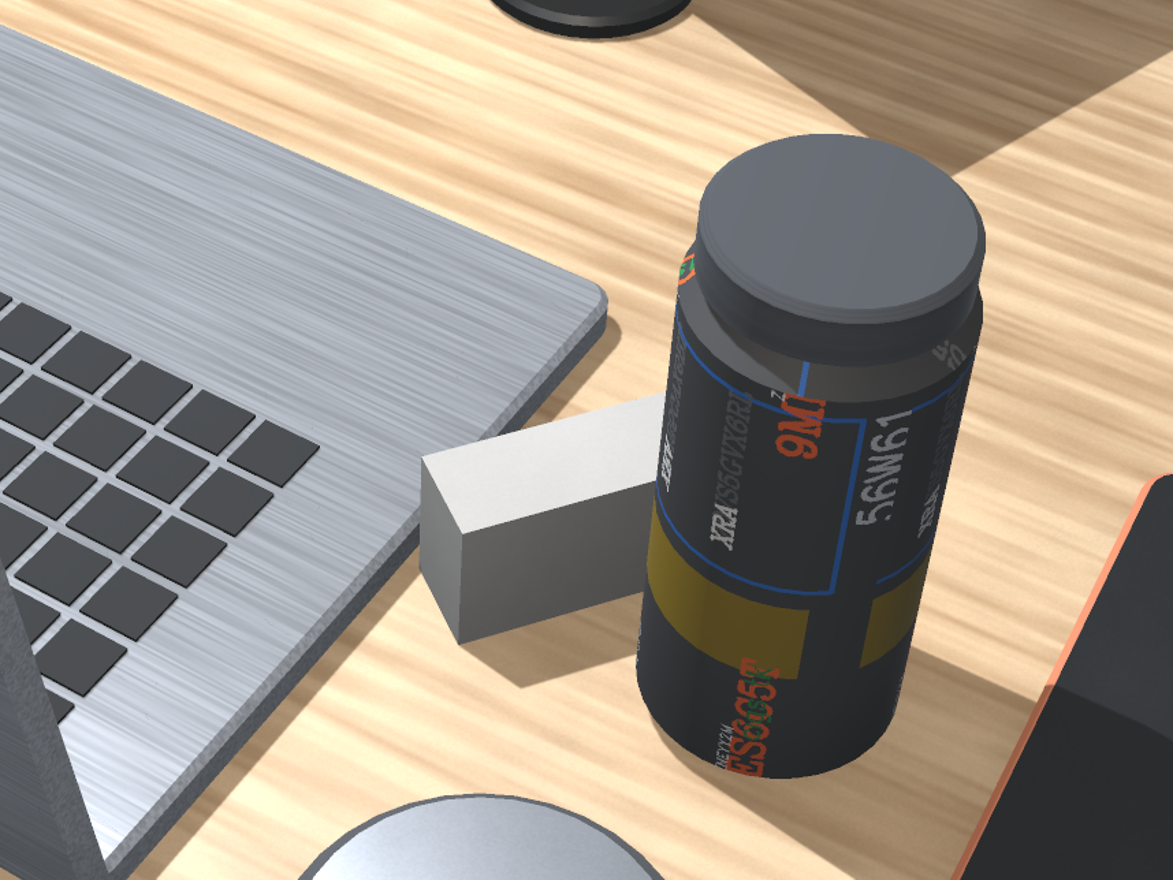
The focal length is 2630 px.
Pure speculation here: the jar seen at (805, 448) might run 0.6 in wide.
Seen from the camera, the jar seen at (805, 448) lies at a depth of 19.9 in.
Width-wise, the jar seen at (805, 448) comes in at 2.3 in.
